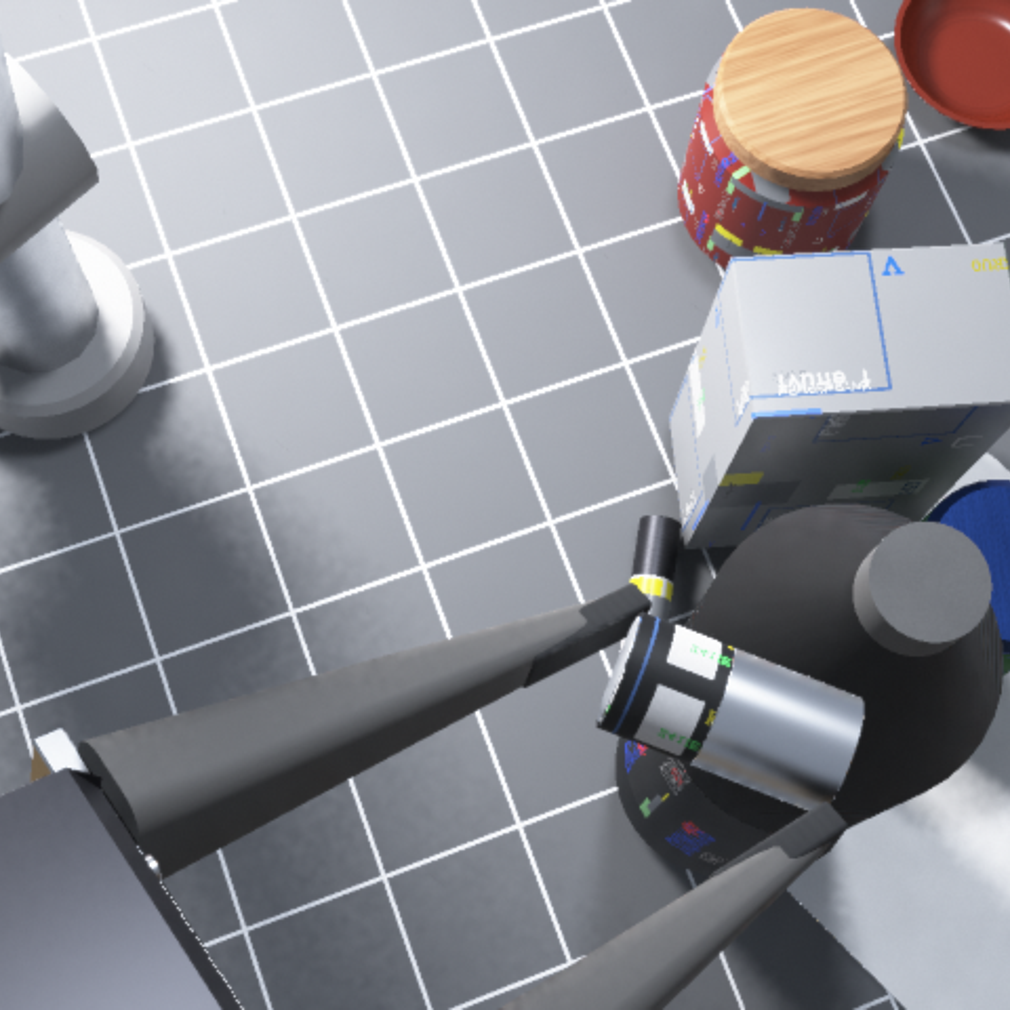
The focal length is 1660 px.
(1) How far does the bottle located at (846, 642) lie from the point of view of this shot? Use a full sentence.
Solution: The camera is separated from the bottle located at (846, 642) by 41.9 cm.
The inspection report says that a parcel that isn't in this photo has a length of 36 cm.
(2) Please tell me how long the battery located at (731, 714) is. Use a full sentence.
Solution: The true length of the battery located at (731, 714), not its pixel size, is 5.1 cm.
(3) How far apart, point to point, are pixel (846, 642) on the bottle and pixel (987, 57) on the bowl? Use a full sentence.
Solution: Going straight from pixel (846, 642) on the bottle to pixel (987, 57) on the bowl covers 47.9 cm.
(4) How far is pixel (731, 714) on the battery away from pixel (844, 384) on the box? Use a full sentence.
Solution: Pixel (731, 714) on the battery and pixel (844, 384) on the box are 25.8 cm apart.
